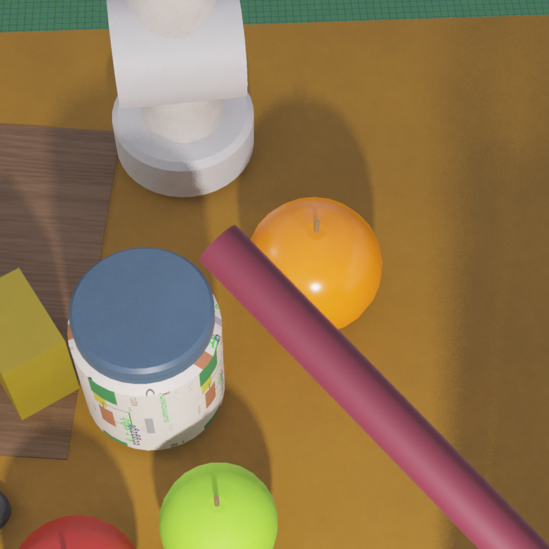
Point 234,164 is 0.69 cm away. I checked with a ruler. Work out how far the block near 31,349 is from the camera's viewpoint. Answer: about 0.581m
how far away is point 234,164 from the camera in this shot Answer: That 0.69 cm doesn't fit this picture. I'd estimate 0.691m.
